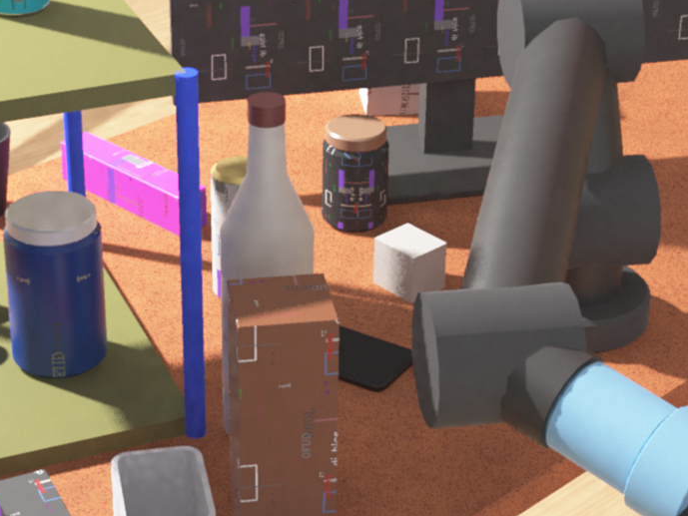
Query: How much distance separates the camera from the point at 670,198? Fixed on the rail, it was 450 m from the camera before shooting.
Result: That 450 m doesn't fit this picture. I'd estimate 1.96 m.
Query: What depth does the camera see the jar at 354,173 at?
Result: 1.84 m
